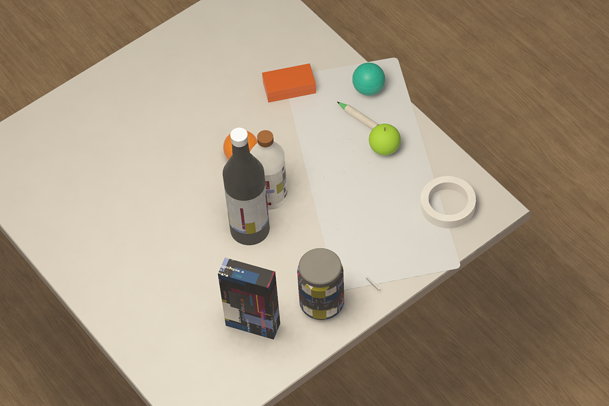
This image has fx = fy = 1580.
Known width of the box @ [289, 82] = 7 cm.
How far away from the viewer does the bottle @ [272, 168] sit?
Around 333 cm.
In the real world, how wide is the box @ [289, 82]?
7 cm.
